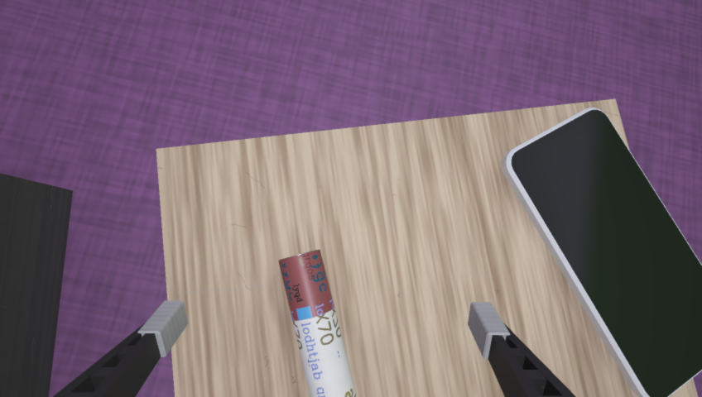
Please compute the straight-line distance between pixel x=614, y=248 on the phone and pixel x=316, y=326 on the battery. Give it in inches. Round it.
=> 7 in
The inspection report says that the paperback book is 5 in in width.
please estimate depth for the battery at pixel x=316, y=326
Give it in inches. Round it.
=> 6 in
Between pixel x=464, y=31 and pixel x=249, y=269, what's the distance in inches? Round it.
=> 7 in
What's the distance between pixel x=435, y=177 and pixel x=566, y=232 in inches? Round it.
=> 3 in
